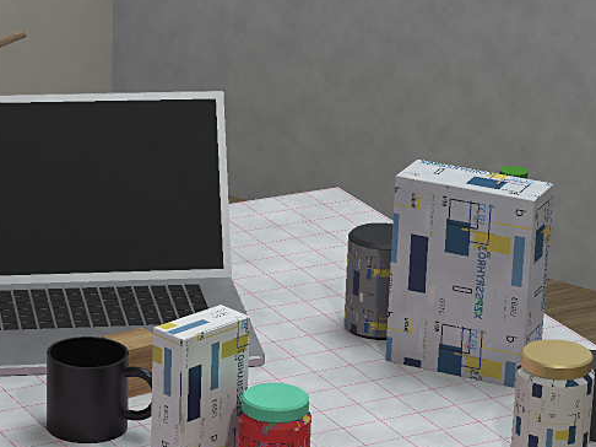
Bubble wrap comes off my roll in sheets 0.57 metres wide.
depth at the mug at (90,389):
2.61 metres
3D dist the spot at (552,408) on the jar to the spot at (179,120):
0.67 metres
